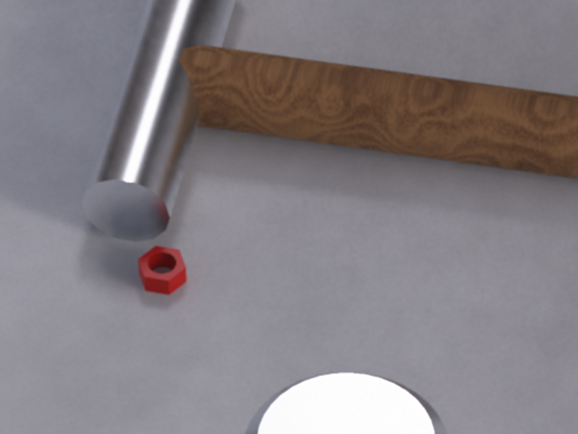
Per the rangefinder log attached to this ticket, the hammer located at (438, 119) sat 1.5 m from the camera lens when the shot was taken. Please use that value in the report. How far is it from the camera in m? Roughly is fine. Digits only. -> 1.5
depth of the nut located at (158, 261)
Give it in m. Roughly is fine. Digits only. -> 1.5
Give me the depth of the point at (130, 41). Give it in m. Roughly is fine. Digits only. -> 1.6
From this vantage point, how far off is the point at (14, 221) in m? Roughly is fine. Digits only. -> 1.5
